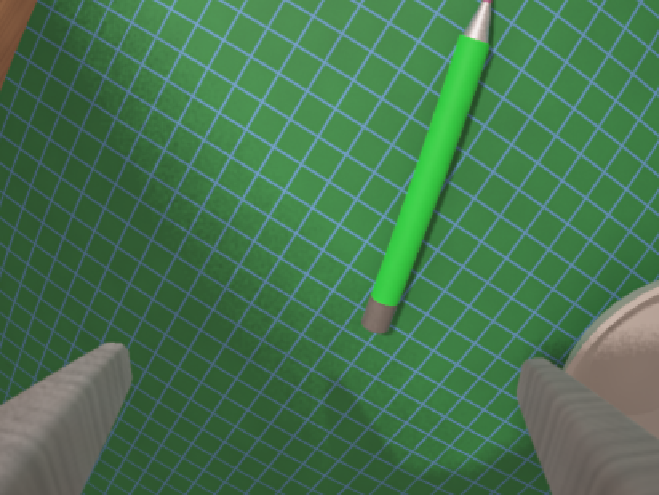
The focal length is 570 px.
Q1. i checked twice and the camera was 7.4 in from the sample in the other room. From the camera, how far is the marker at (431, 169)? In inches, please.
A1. 8.1 in

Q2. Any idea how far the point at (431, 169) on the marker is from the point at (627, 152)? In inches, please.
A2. 3.3 in

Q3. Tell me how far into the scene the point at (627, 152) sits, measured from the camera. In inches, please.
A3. 8.1 in

